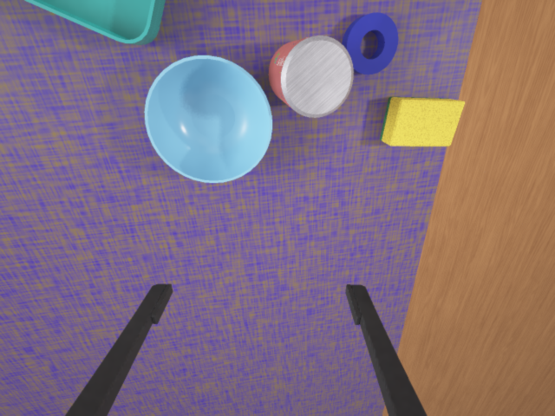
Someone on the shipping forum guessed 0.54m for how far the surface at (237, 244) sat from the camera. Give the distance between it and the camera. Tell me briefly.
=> The camera depth at the surface at (237, 244) is 0.483m.
